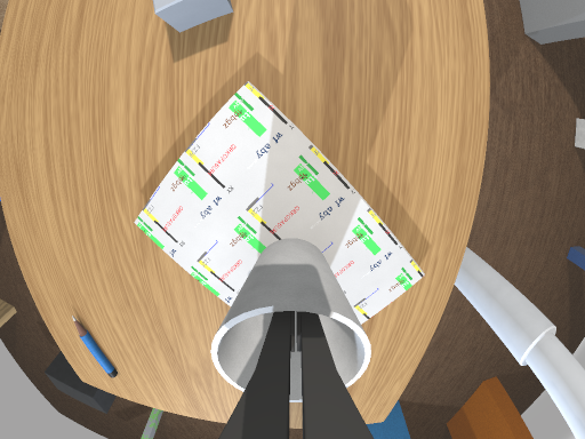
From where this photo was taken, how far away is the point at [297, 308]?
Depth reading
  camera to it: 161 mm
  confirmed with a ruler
161 mm

